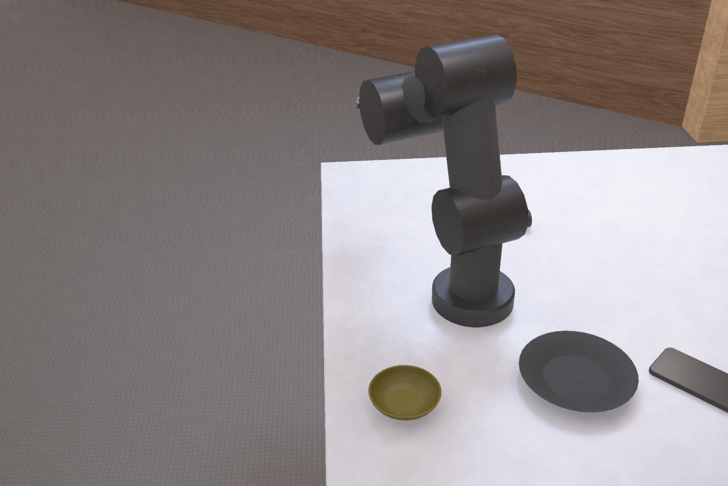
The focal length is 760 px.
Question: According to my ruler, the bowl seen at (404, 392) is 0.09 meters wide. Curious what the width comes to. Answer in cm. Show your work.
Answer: Physical size ≈ 9.0 cm (as stated)
No estimate is needed, so the answer is 9.0 cm.
